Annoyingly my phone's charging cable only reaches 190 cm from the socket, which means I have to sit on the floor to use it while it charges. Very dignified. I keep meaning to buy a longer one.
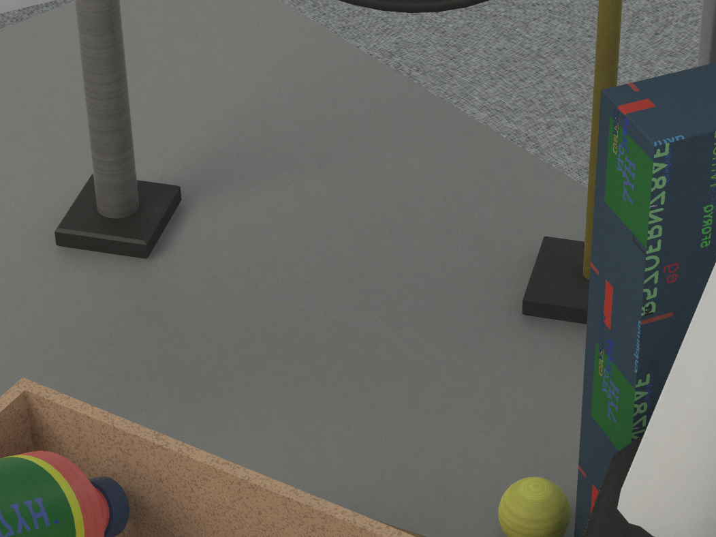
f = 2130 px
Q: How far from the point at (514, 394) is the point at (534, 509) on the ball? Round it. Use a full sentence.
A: The straight-line distance between the point at (534, 509) on the ball and the point at (514, 394) is 14 cm.
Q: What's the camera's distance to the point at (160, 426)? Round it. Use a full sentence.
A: The point at (160, 426) has a depth from the camera of 127 cm.
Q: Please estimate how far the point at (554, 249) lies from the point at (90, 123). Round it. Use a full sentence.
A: The Euclidean distance from the point at (554, 249) to the point at (90, 123) measures 31 cm.
